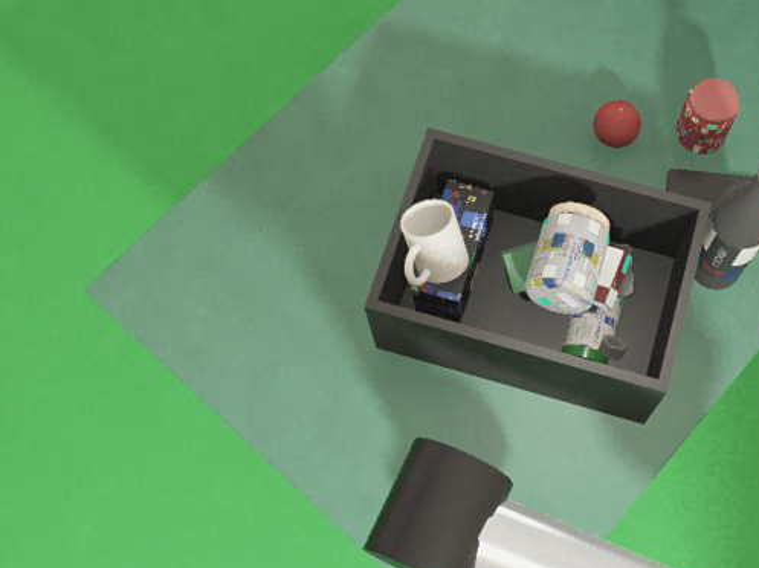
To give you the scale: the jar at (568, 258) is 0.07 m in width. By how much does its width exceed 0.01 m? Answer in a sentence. That comes to 0.06 m.
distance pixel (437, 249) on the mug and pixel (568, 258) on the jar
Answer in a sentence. I get 0.14 m.
